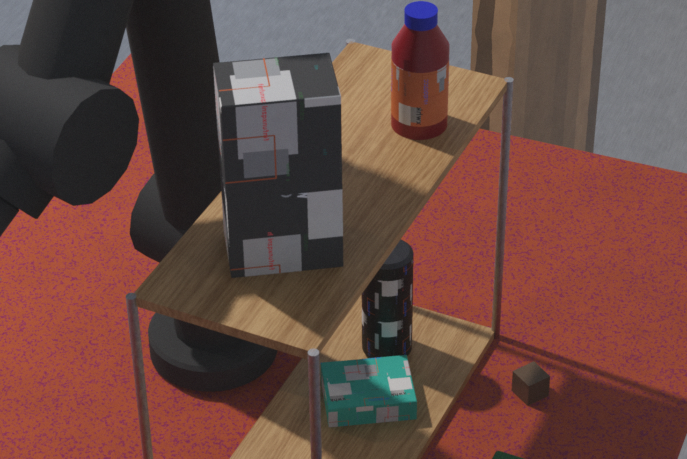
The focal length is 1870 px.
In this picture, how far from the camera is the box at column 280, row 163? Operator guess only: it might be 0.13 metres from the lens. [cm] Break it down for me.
Real span ≈ 18.5 cm
Opposite edges: (275, 57), (289, 271)
Span in pixels = √((289 - 275)² + (271 - 57)²) = 214 px
Depth = focal length × real span / span in pixels = 1870 × 18.5 / 214 = 161.7 cm
